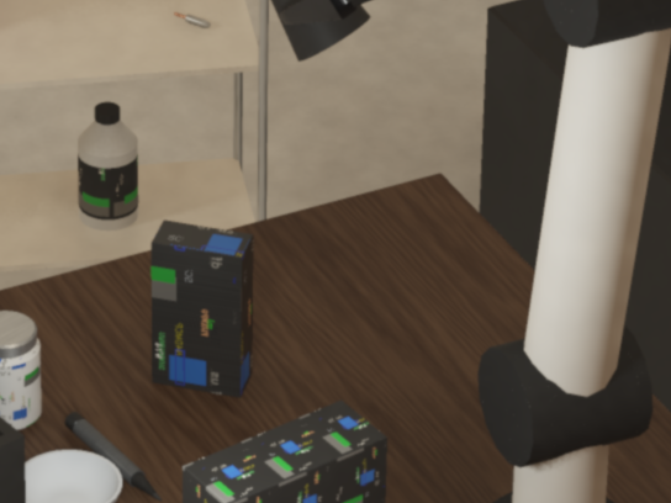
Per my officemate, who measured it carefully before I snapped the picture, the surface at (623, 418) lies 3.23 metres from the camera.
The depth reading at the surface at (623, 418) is 3.23 metres.
